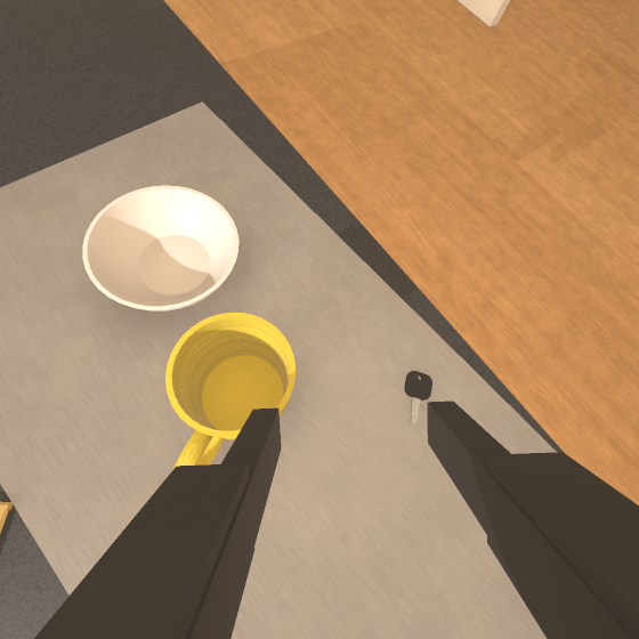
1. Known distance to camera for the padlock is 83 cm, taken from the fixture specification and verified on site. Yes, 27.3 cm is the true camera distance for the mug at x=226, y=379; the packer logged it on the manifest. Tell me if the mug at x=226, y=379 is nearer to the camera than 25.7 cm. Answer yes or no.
No.
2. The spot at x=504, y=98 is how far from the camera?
169.7 cm.
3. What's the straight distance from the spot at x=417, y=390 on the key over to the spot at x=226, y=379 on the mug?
16.8 cm.
